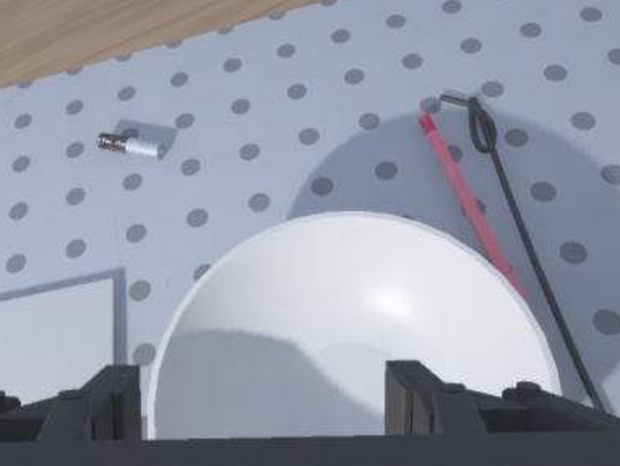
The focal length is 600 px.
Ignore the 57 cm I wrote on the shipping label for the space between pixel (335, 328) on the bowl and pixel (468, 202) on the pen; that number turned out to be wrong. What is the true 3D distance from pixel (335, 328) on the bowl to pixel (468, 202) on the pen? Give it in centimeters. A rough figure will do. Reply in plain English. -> The 3D distance between pixel (335, 328) on the bowl and pixel (468, 202) on the pen comes to 10 cm.
